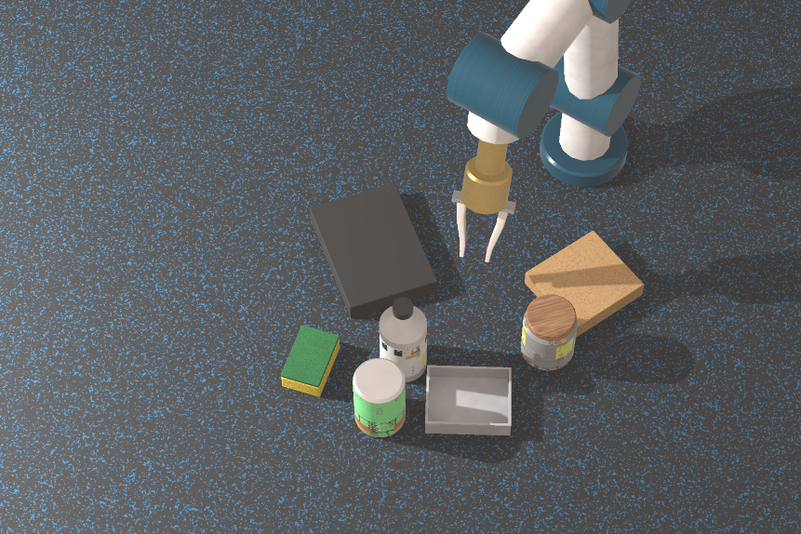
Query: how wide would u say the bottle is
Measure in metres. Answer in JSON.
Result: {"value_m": 0.07}
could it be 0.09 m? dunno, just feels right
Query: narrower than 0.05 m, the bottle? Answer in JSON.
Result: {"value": false}
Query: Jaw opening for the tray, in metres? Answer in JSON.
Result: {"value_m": 0.12}
